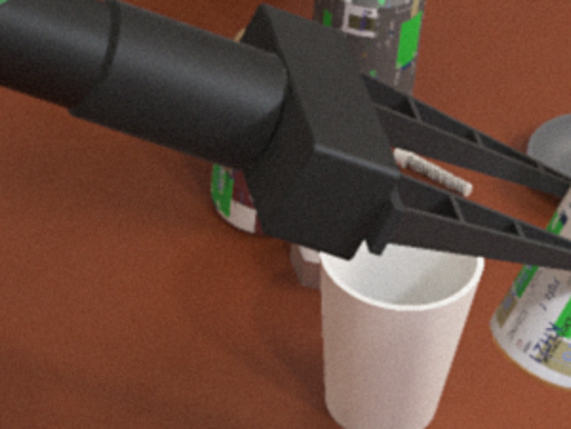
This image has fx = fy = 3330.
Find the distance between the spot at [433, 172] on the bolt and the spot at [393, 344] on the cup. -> 0.24 metres
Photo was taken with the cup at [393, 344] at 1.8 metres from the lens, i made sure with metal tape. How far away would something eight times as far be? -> 14.4 metres
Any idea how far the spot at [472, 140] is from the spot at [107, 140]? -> 0.61 metres
